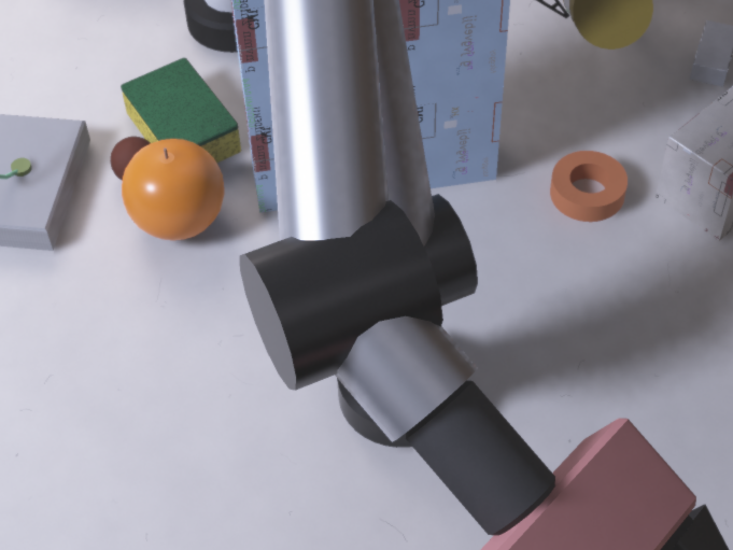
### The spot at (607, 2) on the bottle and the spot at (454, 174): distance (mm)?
187

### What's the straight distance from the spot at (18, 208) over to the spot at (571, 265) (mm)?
442

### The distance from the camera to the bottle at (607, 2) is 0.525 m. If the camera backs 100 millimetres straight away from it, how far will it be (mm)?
625

